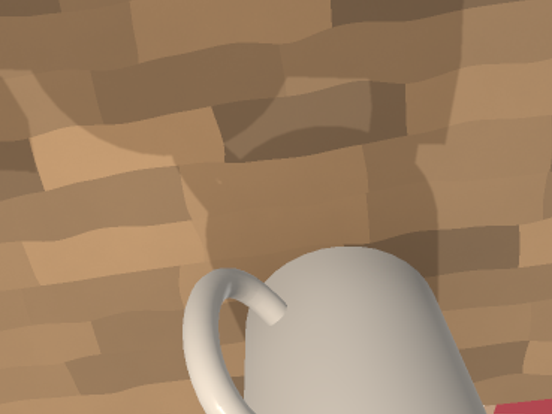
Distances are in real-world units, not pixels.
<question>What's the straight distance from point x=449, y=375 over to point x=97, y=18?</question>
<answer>~152 millimeters</answer>
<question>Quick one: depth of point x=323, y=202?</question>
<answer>~228 millimeters</answer>
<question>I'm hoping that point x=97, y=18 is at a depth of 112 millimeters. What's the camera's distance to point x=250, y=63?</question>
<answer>~206 millimeters</answer>
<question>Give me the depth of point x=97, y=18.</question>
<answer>~199 millimeters</answer>
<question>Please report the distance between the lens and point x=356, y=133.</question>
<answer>~217 millimeters</answer>
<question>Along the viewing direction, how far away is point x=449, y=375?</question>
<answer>~179 millimeters</answer>
